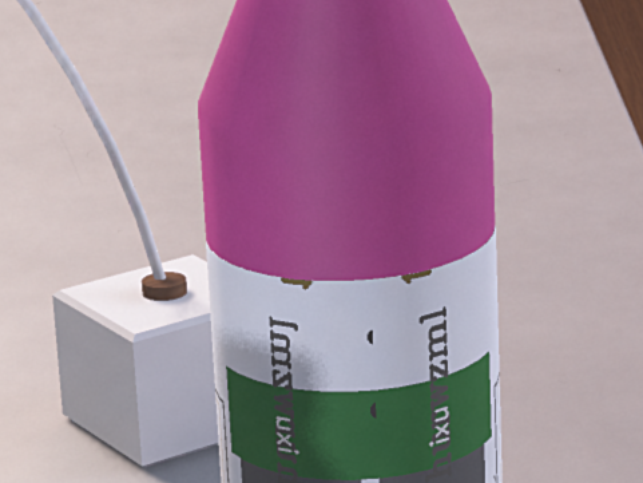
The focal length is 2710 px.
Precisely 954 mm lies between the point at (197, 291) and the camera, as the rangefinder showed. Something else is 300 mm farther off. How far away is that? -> Going by the figure you gave, it's 1254 mm.
